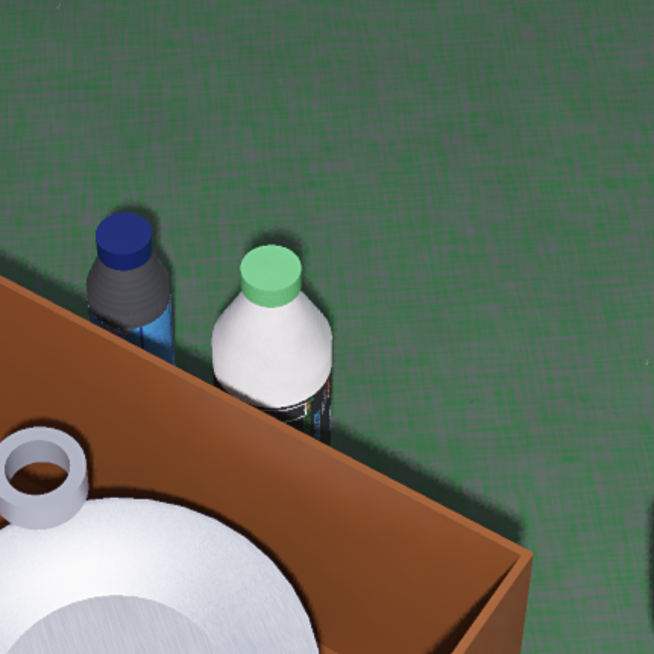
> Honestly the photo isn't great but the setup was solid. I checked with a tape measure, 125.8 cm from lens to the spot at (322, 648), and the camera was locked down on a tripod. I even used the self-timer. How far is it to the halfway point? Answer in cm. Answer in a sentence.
That would be 62.9 cm.
